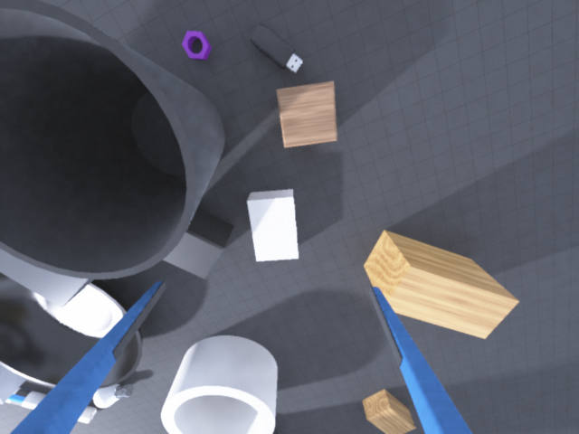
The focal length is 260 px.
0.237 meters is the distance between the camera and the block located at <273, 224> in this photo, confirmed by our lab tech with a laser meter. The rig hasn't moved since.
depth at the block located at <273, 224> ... 0.237 meters
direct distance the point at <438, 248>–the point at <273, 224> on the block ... 0.177 meters
